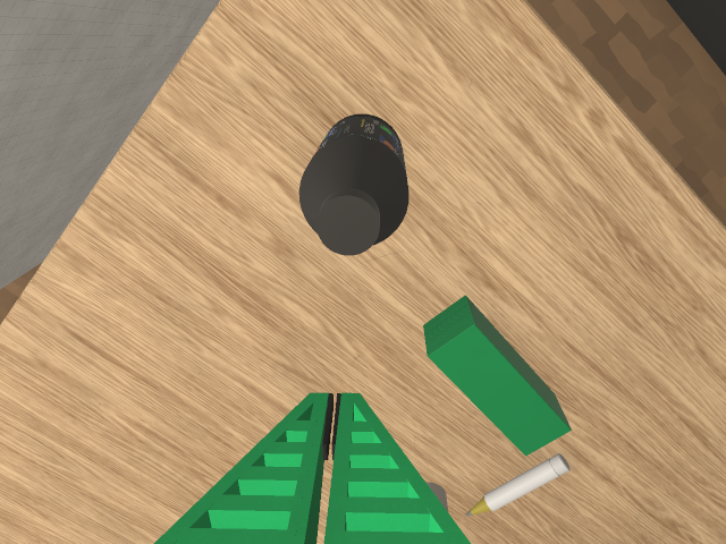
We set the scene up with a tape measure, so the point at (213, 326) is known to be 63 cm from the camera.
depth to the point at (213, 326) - 63 cm
